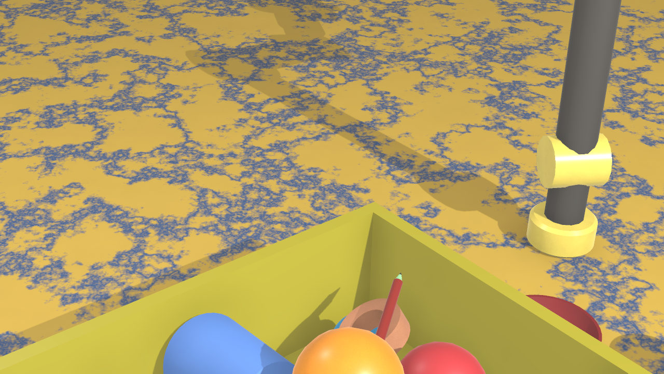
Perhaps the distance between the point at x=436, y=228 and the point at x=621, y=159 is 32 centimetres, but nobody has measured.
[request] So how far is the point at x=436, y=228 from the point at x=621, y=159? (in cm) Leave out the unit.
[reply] 31.5
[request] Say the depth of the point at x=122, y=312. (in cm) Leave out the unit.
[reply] 67.2
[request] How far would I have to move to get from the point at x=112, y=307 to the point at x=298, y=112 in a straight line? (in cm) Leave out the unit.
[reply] 48.7
